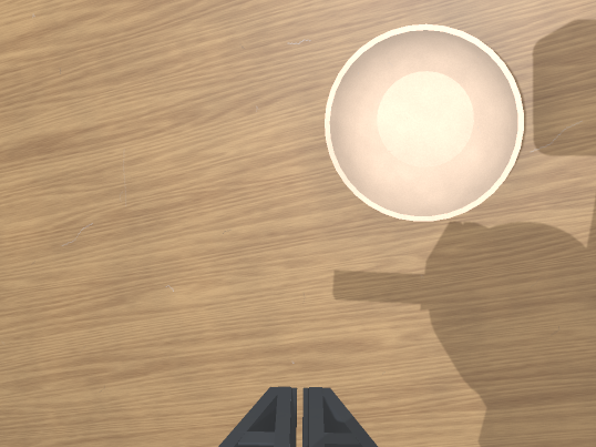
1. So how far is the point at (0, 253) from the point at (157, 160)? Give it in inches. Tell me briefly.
The straight-line distance between the point at (0, 253) and the point at (157, 160) is 5.9 inches.
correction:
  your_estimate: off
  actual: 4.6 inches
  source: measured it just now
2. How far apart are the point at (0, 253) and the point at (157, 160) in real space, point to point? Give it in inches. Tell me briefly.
Taking depth into account, the point at (0, 253) and the point at (157, 160) are 4.6 inches apart.
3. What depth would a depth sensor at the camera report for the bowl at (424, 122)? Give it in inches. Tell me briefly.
The camera sees the bowl at (424, 122) at a depth of 12.2 inches.
